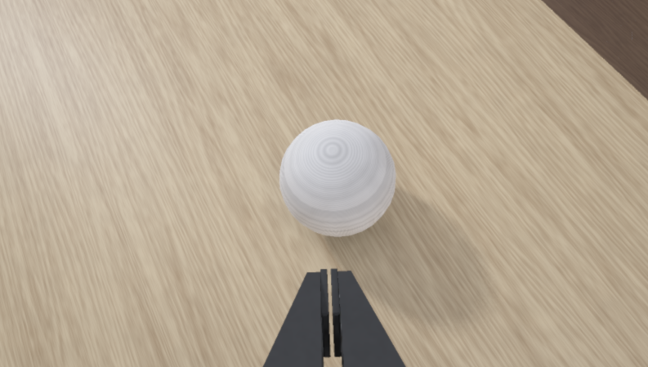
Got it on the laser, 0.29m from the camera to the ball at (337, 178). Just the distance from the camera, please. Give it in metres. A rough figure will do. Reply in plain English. The z-distance from the camera to the ball at (337, 178) is 0.29m.
